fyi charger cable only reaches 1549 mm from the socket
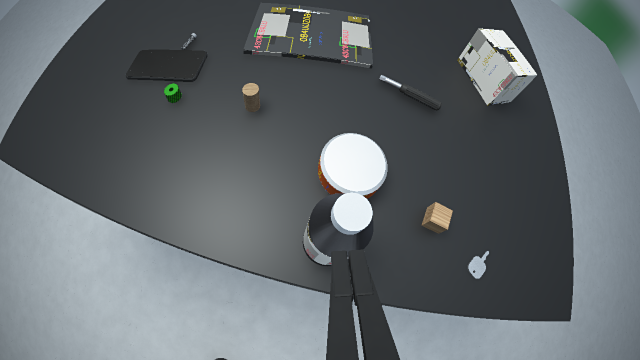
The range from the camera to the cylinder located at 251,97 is 363 mm.
